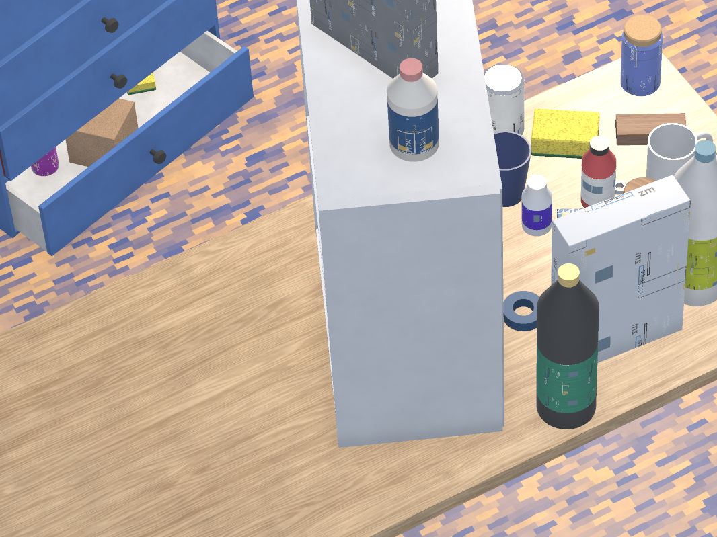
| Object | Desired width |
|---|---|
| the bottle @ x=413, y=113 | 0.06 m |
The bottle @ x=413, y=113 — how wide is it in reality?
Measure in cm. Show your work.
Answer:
Distance ≈ 389.9 cm
Edges: (388, 111), (437, 108)
Apparent span = √((437 - 388)² + (111 - 108)²) = 49 px
Focal length ≈ 2960 px
Real span = distance × apparent span / focal length = 389.9 × 49 / 2960 = 6.5 cm
